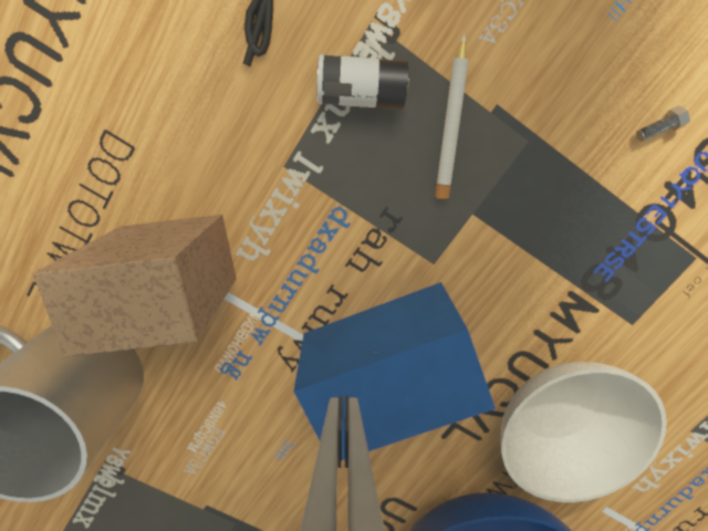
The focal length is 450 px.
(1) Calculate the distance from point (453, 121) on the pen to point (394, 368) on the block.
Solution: ~151mm
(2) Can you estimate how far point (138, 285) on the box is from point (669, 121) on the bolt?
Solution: ~315mm
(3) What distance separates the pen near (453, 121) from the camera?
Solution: ~269mm
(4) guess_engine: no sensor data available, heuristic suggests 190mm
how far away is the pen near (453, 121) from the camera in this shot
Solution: ~269mm
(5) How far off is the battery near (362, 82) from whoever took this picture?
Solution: ~244mm
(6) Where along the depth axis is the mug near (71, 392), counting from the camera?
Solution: ~260mm
